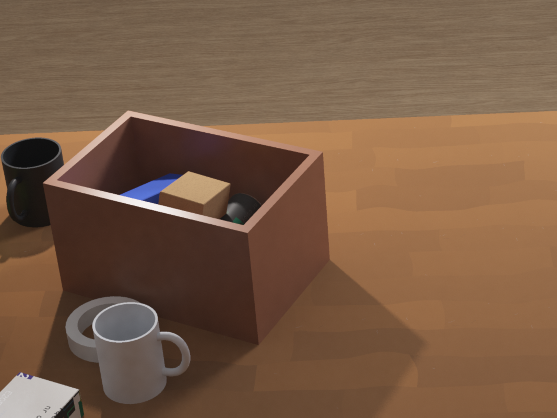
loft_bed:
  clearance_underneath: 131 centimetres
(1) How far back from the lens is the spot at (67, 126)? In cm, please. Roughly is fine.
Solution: 426
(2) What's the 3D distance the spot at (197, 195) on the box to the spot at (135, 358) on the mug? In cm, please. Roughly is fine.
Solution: 24
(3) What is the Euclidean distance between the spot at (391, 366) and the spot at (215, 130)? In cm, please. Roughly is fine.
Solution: 41
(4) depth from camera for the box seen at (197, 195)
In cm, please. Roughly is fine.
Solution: 186
